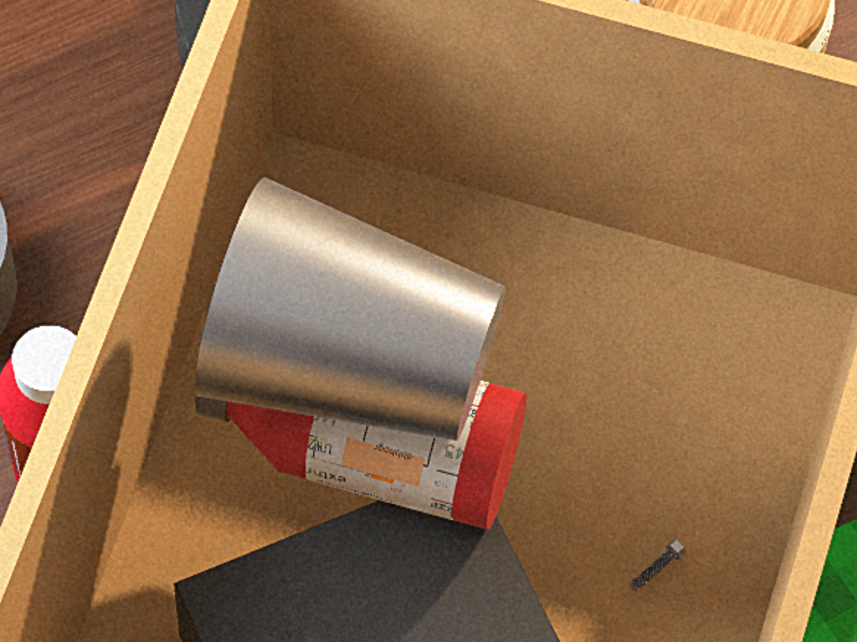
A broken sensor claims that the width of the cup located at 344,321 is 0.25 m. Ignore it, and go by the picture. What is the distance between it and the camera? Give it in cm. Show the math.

Real span ≈ 7.6 cm
Edges: (320, 416), (382, 231)
Span in the image = sqrt((382 - 320)^2 + (416 - 231)^2) = 195 px
Focal length ≈ 3070 px
Distance = focal length * real span / span in the image = 3070 * 7.6 / 195 = 119.7 cm
